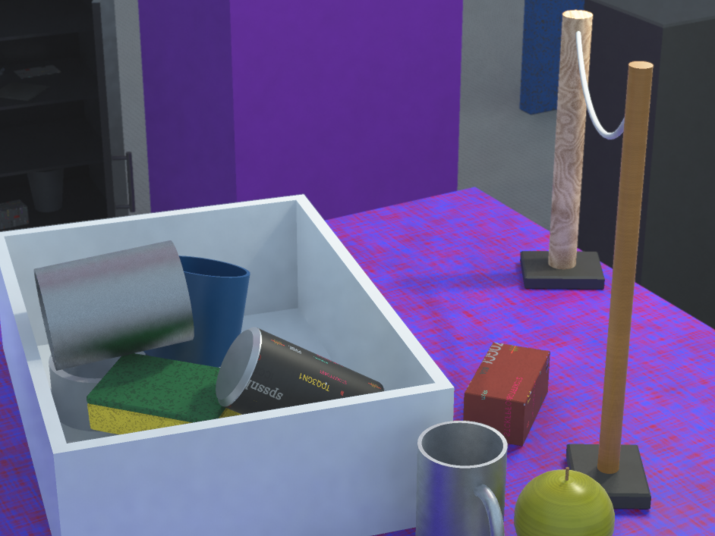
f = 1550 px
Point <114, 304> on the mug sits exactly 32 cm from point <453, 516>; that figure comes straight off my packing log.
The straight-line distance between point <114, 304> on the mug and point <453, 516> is 32 cm.
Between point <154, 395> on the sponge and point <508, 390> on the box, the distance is 30.9 cm.
